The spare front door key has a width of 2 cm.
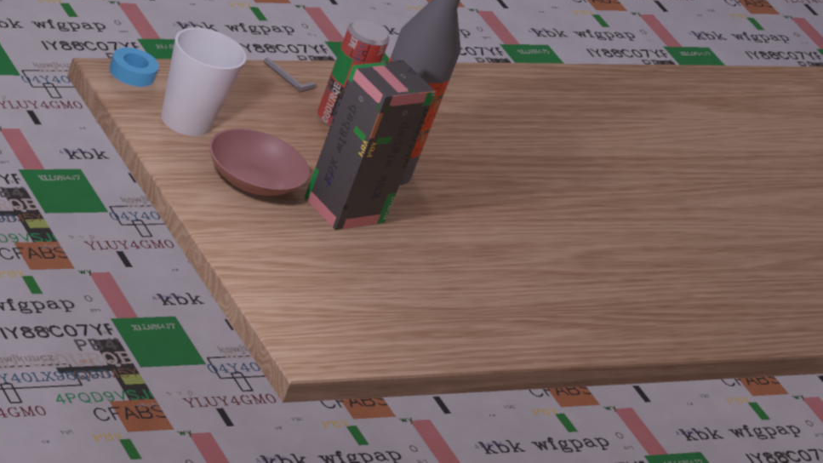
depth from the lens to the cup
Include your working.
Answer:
Physical span ≈ 7.5 cm
Edges: (170, 68), (226, 96)
Span in the image = √((226 − 170)² + (96 − 68)²) = 63 px
Focal length ≈ 3200 px
Distance = focal length × physical span / span in the image = 3200 × 7.5 / 63 = 381.0 cm
